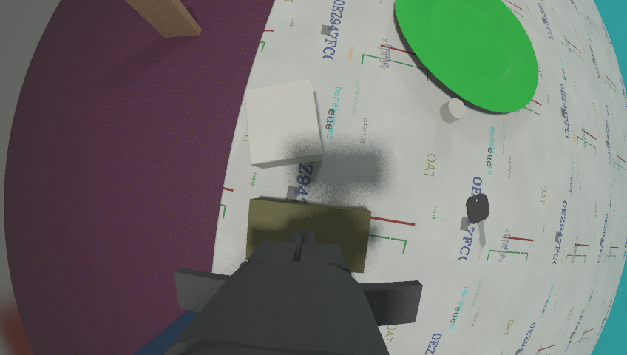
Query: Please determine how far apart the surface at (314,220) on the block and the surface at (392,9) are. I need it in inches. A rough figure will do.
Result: 9 inches
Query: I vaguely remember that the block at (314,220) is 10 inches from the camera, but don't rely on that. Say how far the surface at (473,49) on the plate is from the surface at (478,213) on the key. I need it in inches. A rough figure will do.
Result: 7 inches
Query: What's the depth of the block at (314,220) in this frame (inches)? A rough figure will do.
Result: 7 inches
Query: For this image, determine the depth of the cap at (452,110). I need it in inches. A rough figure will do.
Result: 7 inches
